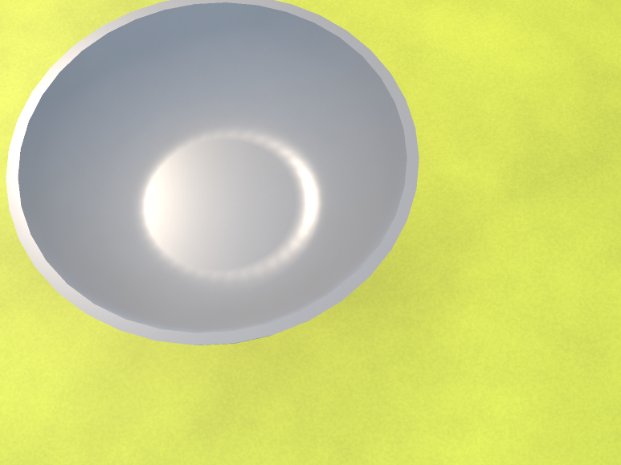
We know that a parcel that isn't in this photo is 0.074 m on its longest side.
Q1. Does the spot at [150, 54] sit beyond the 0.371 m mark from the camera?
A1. no

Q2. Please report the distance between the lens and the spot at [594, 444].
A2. 0.265 m

